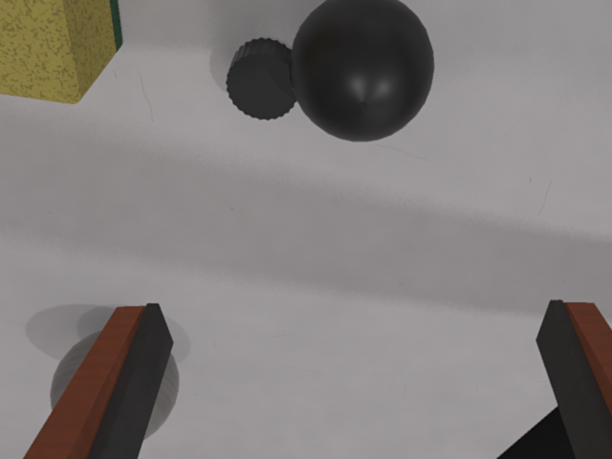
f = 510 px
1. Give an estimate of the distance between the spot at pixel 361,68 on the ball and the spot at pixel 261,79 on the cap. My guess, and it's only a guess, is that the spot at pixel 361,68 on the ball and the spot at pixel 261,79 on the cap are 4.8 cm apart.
4.6 cm
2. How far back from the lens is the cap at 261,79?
16.8 cm
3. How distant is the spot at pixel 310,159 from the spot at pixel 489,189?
7.4 cm
